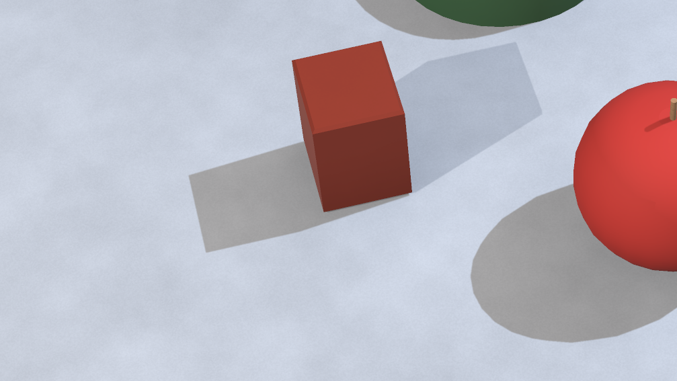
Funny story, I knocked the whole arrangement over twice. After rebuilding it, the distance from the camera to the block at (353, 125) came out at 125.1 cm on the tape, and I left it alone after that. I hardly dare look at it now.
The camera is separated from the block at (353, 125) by 125.1 cm.
